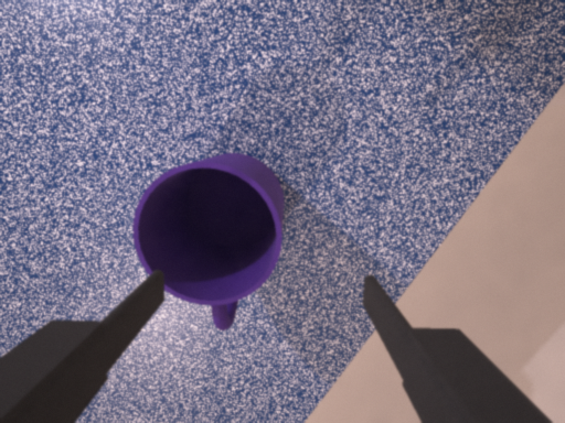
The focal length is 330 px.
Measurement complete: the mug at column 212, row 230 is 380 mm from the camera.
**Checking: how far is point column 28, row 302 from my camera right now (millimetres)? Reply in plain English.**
The range from the camera to point column 28, row 302 is 410 mm.

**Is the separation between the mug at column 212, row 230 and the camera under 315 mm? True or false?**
False.

